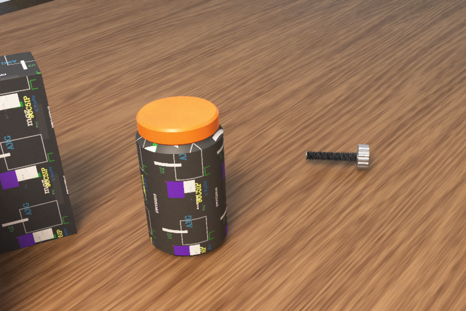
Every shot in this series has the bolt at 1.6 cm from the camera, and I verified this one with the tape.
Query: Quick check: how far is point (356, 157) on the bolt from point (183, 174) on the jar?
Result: Around 24.8 cm.
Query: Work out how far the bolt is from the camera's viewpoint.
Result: I think there's been a mix-up: it looks like 65.5 cm, not 1.6 cm.
